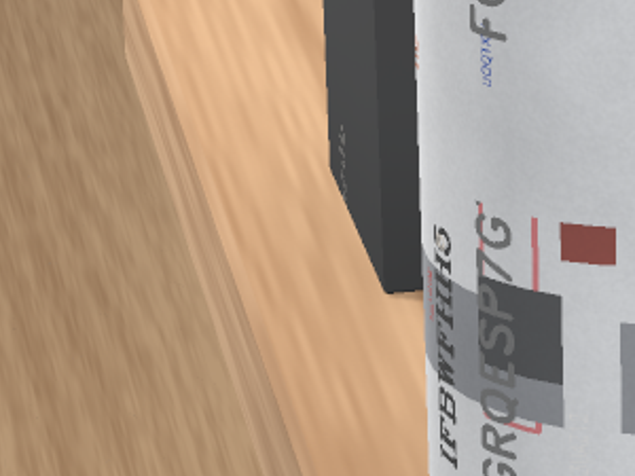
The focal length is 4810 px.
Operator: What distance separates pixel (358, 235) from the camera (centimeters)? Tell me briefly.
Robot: Approximately 90.5 cm.
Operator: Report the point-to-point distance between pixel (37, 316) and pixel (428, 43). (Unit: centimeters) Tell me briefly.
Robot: Straight line: 236.1 cm.
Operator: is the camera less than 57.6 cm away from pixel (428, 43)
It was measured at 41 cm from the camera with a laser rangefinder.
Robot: Yes
